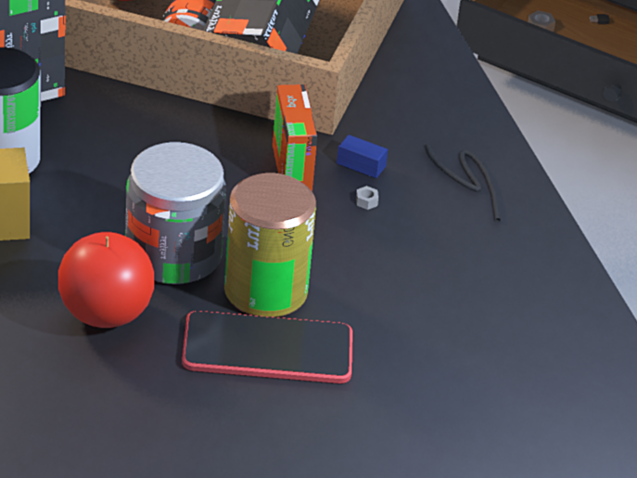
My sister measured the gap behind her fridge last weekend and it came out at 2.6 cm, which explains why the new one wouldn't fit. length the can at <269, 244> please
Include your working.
Depth ≈ 197.7 cm
Edge pixels: (263, 316), (275, 173)
Size in pixels = √((275 - 263)² + (316 - 173)²) = 144 px
Focal length ≈ 2260 px
Actual size = depth × size in pixels / focal length = 197.7 × 144 / 2260 = 12.6 cm
